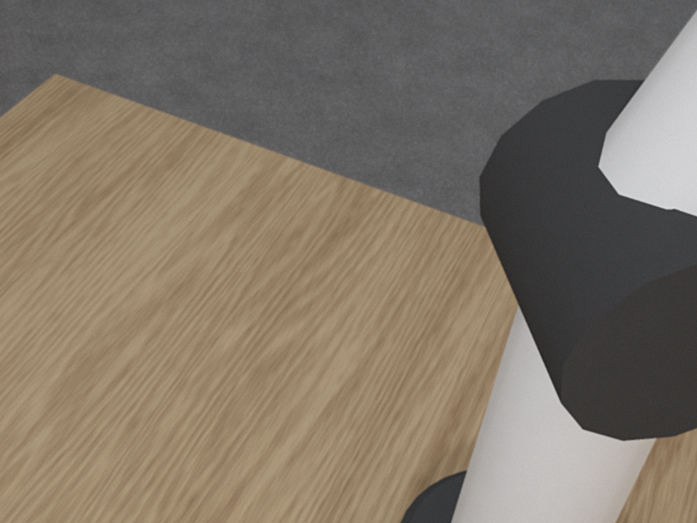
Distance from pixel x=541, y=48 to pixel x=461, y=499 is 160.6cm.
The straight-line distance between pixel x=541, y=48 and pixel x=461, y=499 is 160.6cm.
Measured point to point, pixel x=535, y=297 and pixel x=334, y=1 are 171.4cm apart.
